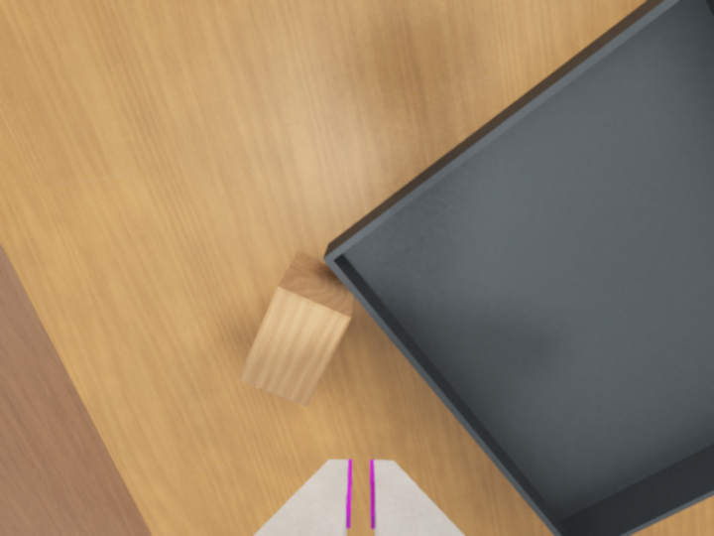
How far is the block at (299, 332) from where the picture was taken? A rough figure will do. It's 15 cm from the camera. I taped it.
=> 15 cm
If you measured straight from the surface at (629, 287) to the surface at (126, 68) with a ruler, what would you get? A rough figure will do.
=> around 22 cm
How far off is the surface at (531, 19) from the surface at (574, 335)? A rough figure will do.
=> around 13 cm
